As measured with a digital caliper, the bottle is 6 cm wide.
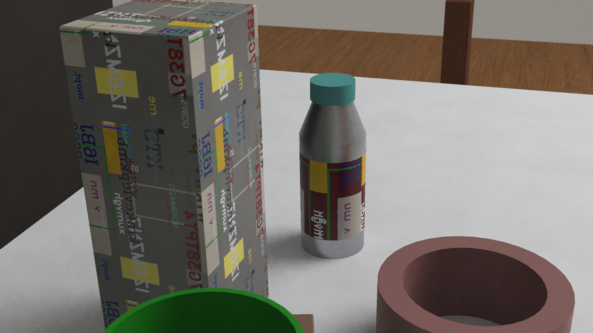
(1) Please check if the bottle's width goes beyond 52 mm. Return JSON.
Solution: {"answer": true}
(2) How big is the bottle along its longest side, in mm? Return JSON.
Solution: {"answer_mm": 173}
